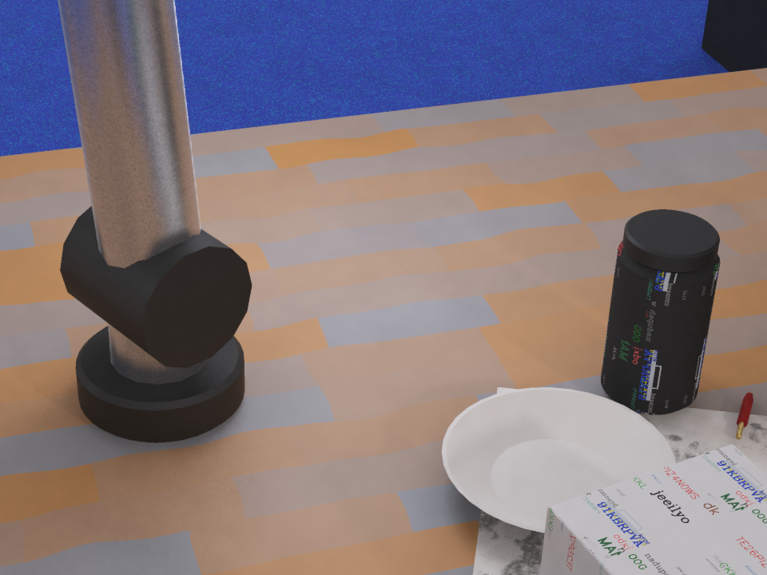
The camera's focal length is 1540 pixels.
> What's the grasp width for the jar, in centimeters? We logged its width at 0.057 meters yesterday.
5.7 centimetres wide.
